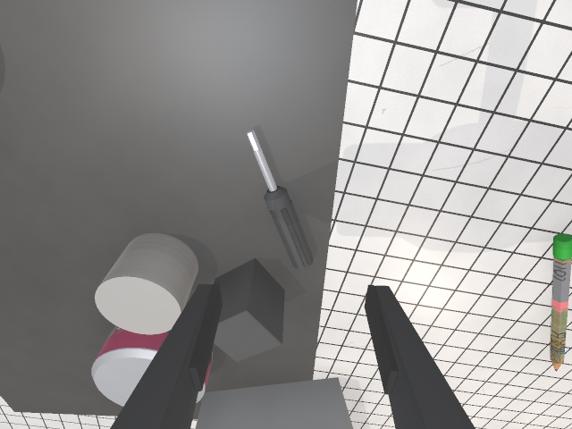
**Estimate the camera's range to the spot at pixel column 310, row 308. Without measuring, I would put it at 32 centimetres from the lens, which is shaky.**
24.1 centimetres

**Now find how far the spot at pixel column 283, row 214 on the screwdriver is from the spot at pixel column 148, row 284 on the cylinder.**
8.3 centimetres

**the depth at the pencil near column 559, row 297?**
21.7 centimetres

